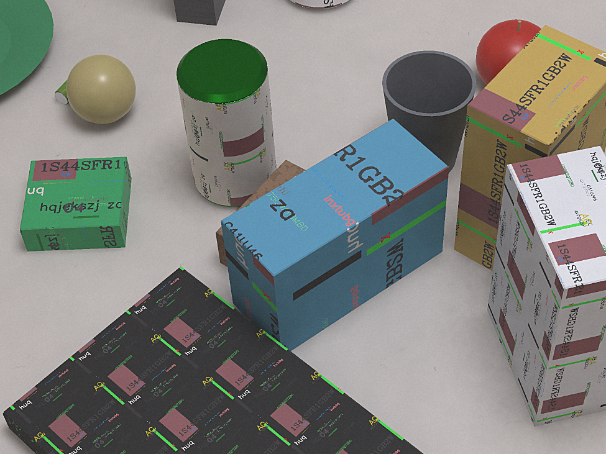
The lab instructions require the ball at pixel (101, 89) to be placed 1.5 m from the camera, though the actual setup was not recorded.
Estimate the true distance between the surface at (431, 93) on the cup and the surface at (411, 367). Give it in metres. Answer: 0.23
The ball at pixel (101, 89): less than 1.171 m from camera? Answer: yep
